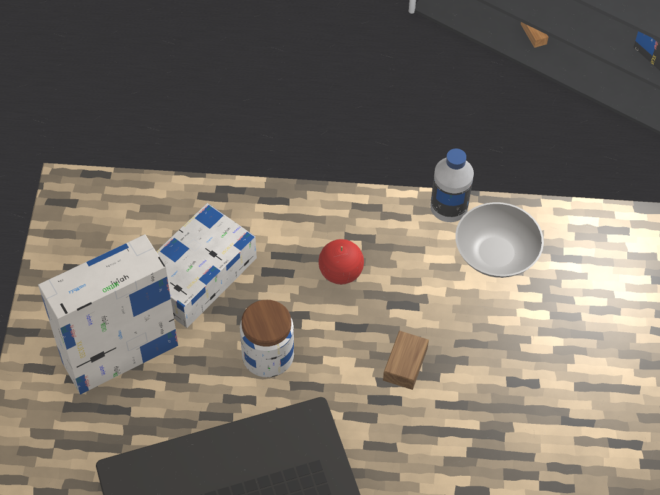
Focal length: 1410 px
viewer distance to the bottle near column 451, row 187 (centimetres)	215
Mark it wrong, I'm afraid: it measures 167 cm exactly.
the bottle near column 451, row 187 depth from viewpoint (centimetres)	167
